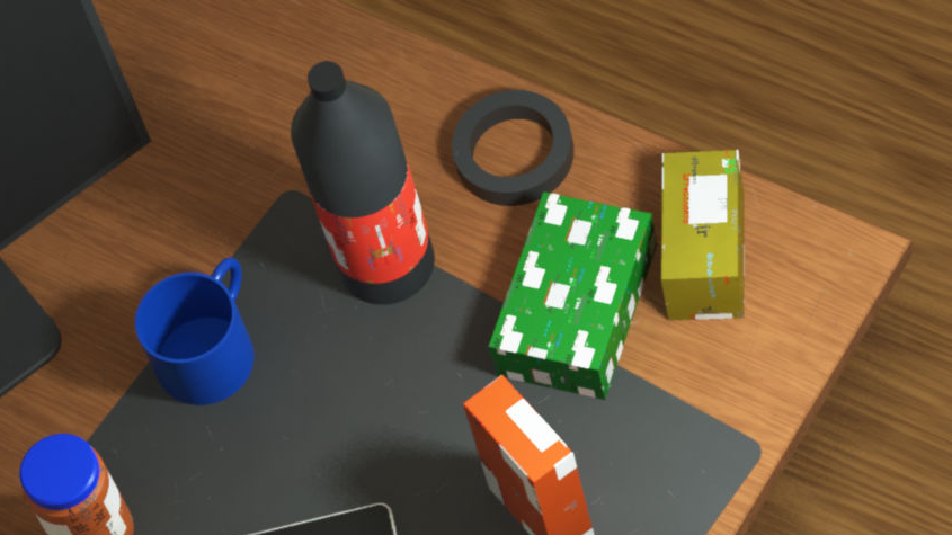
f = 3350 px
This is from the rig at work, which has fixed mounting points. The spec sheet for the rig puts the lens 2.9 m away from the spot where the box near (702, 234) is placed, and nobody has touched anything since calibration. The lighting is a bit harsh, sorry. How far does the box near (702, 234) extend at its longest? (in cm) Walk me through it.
Depth = 290.0 cm (from the question)
Endpoints: (702, 151), (702, 318)
Apparent size = 318 − 151 = 167 px
Actual size = depth × apparent size ÷ focal length = 290.0 × 167 ÷ 3350 = 14.5 cm
